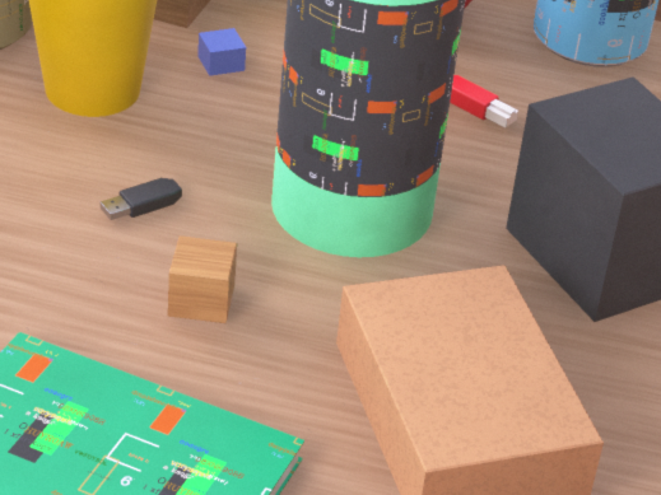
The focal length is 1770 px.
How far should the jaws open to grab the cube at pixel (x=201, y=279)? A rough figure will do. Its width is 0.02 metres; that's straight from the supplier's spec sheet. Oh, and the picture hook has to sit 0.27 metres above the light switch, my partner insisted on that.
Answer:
0.02 metres
